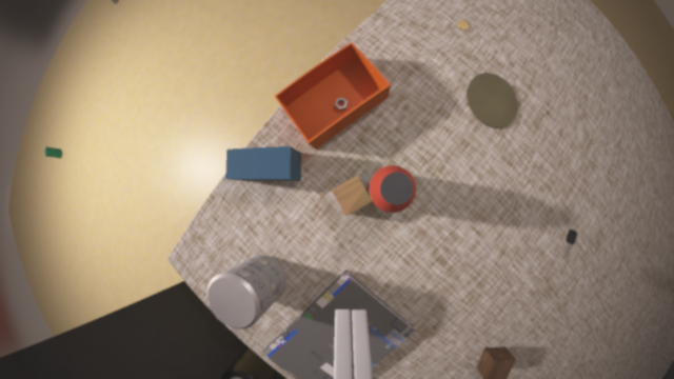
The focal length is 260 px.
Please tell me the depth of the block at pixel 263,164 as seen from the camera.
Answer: 32.5cm
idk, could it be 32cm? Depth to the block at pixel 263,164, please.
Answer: 32.5cm
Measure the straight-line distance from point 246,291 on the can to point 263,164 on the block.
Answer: 15.7cm
